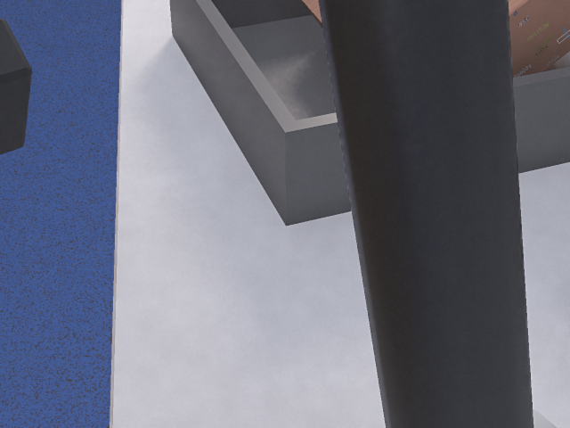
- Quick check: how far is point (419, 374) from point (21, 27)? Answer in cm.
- Roughly 286.9 cm.
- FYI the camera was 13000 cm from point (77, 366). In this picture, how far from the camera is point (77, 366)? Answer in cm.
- Roughly 189.5 cm. The 13000 cm figure must have the wrong number or unit.
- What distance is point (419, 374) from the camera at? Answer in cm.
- Its depth is about 31 cm.
